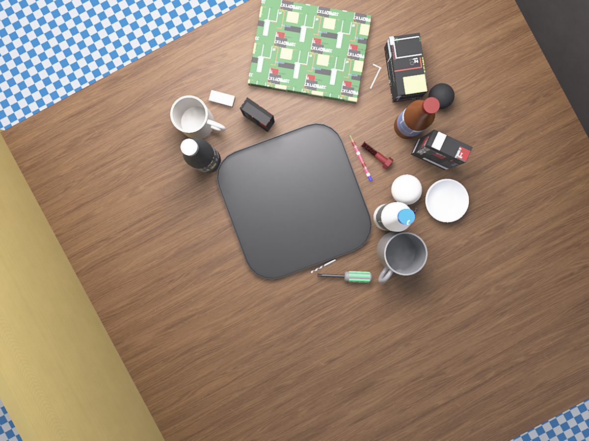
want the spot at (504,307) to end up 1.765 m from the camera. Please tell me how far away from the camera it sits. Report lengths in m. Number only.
1.286

